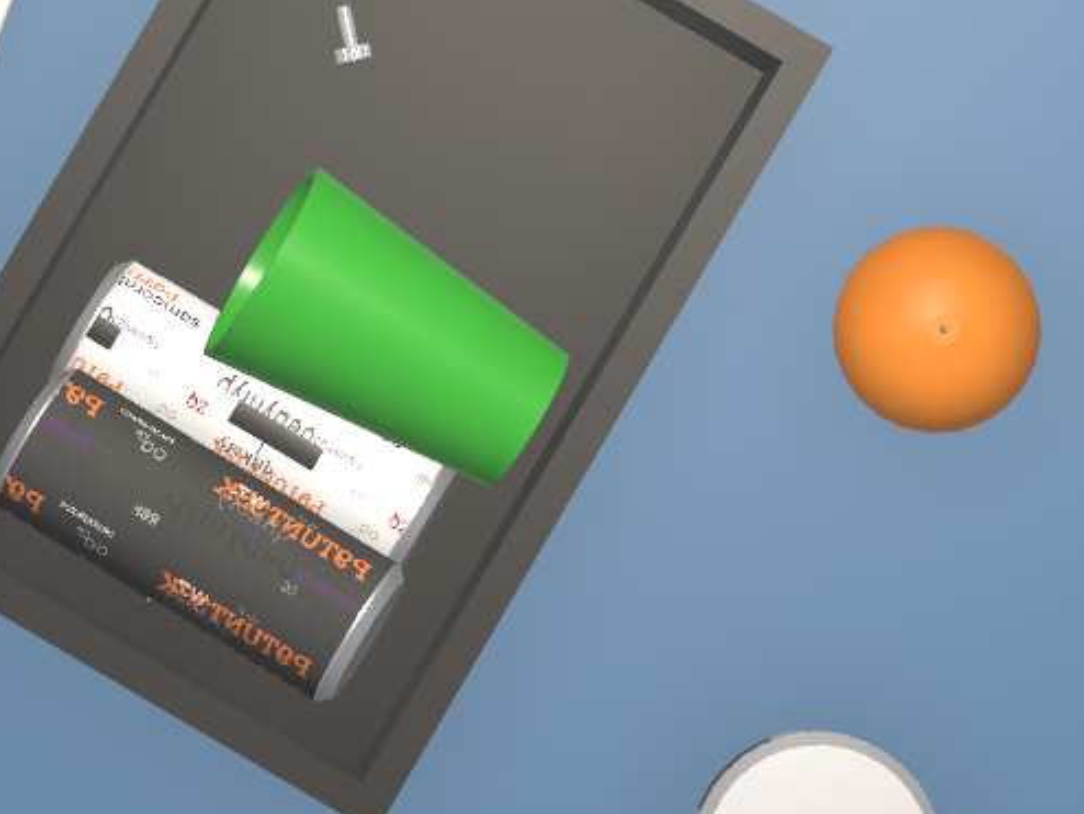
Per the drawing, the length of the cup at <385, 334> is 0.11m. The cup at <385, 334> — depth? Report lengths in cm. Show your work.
Physical size ≈ 11.0 cm, as given
Edge pixels: (253, 257), (539, 420)
Size in pixels = √((539 − 253)² + (420 − 257)²) = 329 px
Focal length ≈ 9700 px
Depth = focal length × physical size ÷ size in pixels = 9700 × 11.0 ÷ 329 = 324.3 cm
